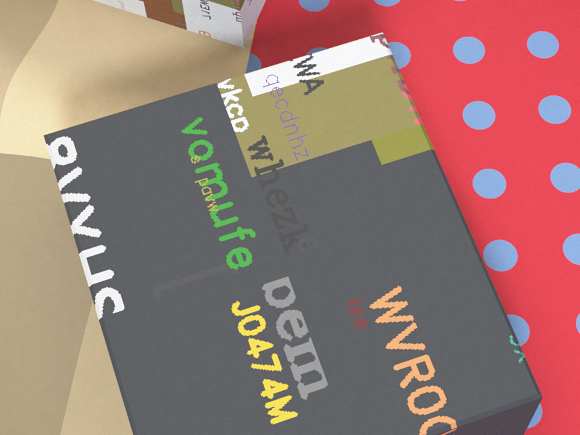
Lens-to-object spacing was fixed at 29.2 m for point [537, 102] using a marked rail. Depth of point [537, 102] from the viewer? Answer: 29.2 m can't be right. It looks like about 29.2 cm.
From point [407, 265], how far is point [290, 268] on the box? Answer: approx. 2.2 cm
